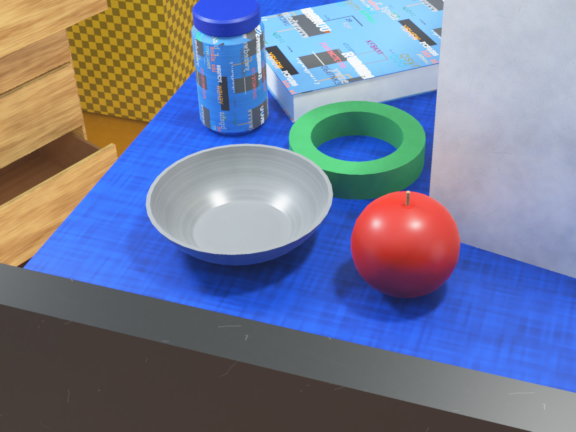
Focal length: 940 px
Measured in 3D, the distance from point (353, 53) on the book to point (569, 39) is 33 cm.
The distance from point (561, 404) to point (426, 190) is 46 cm.
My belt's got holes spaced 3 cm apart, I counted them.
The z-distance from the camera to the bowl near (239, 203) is 74 cm.
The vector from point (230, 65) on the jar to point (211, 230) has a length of 15 cm.
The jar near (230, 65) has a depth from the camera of 77 cm.
